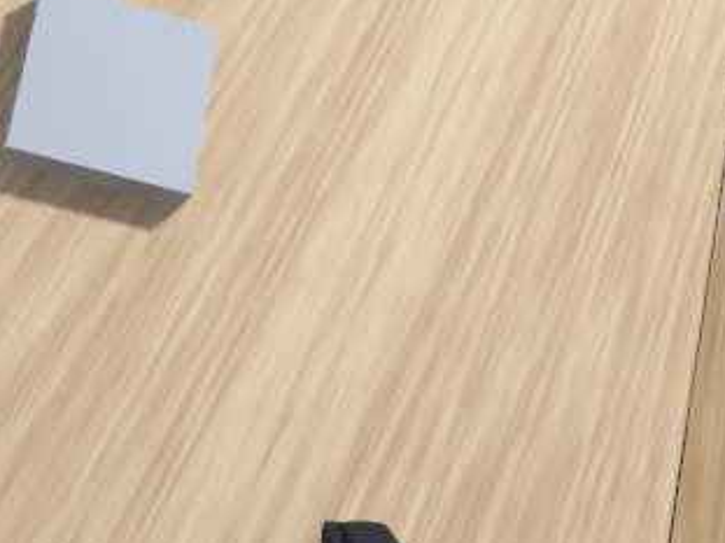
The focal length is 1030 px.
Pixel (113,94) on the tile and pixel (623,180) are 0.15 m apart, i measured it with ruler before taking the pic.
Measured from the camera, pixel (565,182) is 0.3 m away.
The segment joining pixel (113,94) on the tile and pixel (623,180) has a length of 0.15 m.
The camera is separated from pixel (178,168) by 0.24 m.
